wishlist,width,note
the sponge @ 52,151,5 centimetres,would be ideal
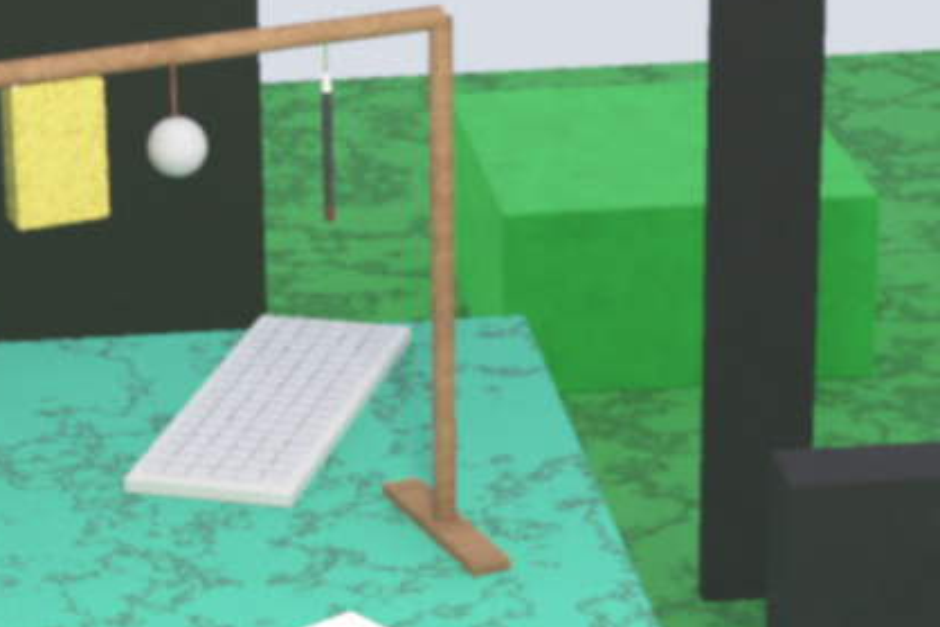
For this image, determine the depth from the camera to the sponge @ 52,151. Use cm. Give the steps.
True span ≈ 6.8 cm
Edge pixels: (3, 155), (104, 149)
Apparent span = √((104 − 3)² + (155 − 149)²) = 101 px
Focal length ≈ 3450 px
Depth = focal length × true span ÷ apparent span = 3450 × 6.8 ÷ 101 = 232.3 cm
